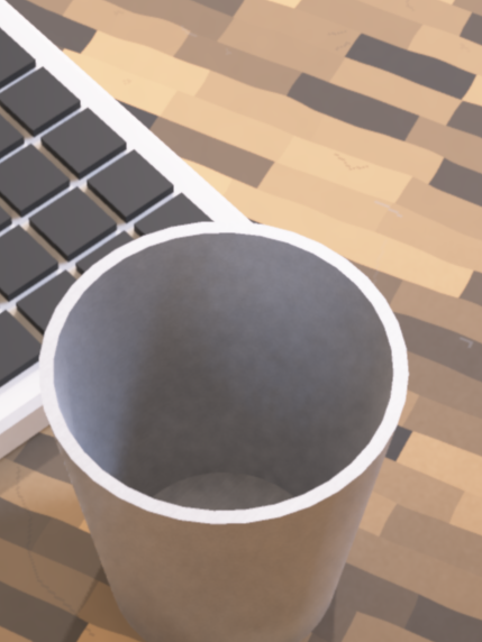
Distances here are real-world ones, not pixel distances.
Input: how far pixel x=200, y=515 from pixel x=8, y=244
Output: 0.147 metres
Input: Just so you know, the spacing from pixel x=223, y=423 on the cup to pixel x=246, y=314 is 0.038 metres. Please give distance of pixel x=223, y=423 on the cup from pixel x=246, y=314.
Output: 0.038 metres
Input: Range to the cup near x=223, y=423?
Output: 0.584 metres
